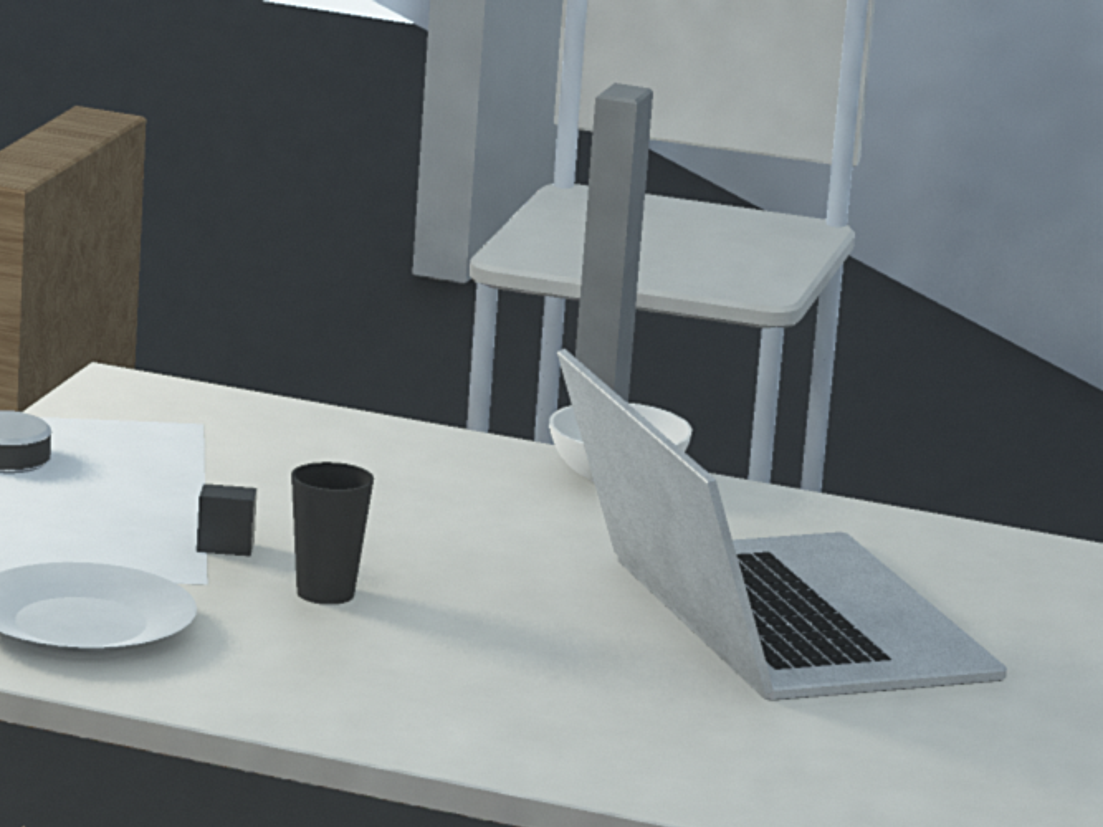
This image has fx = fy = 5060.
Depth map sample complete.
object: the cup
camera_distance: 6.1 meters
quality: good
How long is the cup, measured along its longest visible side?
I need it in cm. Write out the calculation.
Distance = 610.0 cm (your figure)
Endpoints: (332, 462), (332, 604)
Size in pixels = 604 - 462 = 142 px
True size = distance * size in pixels / focal length = 610.0 * 142 / 5060 = 17.1 cm
